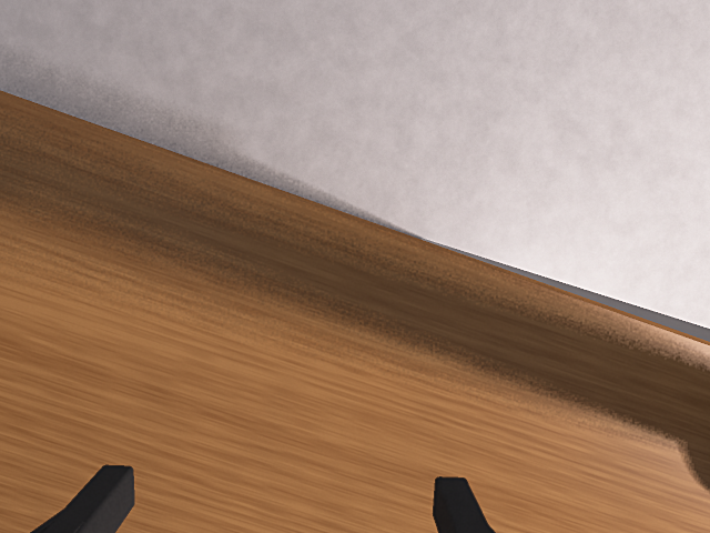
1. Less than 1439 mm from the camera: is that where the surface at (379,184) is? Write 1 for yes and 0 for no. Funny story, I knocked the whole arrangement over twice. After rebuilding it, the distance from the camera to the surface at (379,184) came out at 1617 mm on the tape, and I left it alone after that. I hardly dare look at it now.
0
